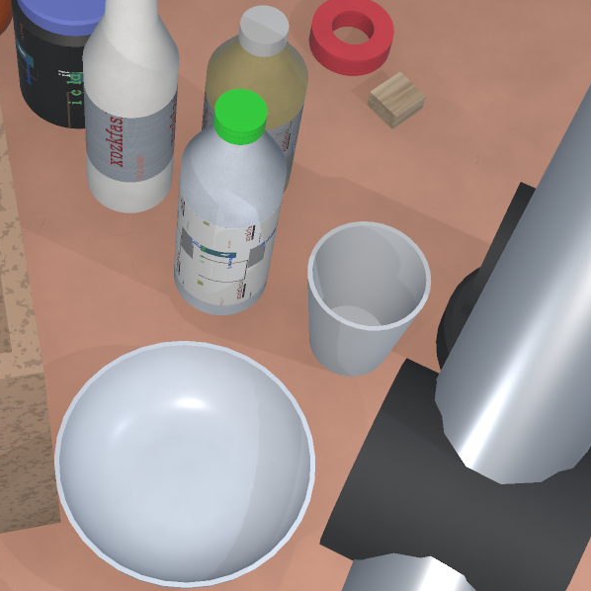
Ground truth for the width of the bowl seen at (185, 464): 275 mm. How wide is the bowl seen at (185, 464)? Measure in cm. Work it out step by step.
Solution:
Physical size: about 27.5 cm (as stated)
No estimate is needed, so the answer is 27.5 cm.
